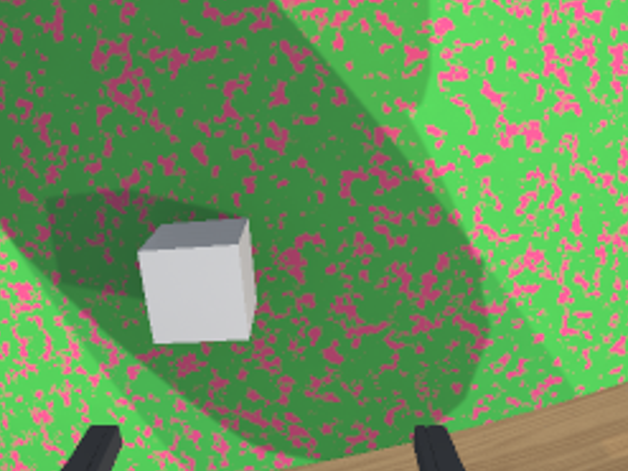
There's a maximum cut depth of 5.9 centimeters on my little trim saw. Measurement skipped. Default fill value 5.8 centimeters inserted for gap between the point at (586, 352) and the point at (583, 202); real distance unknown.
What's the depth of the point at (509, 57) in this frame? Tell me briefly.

Approximately 19.3 centimeters.

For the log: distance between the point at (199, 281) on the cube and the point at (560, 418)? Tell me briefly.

roughly 107.7 centimeters

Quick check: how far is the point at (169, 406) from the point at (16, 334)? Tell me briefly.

Somewhere around 7.4 centimeters.

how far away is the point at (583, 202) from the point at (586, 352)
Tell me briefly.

Looks like 6.8 centimeters.

